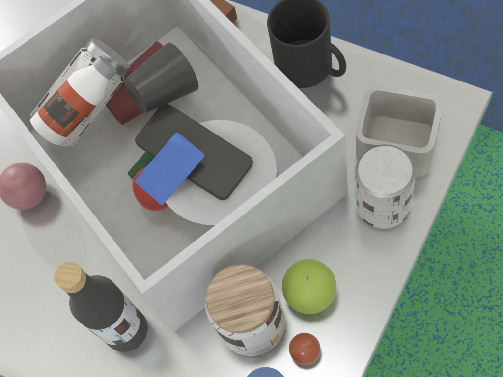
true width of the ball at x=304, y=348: 0.039 metres
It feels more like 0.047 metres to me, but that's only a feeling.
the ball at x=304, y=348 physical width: 0.039 metres
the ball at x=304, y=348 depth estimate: 0.989 metres
